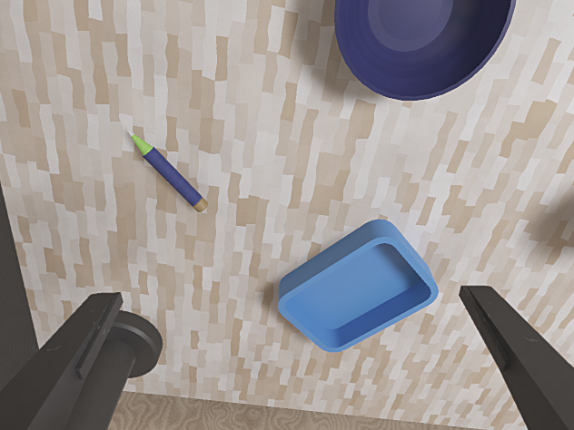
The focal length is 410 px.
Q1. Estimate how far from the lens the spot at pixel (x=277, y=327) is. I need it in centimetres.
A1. 44.6

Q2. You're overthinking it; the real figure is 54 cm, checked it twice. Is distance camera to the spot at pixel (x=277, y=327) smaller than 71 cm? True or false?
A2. true

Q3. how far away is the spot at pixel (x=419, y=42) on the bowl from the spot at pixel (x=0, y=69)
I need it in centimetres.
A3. 37.8

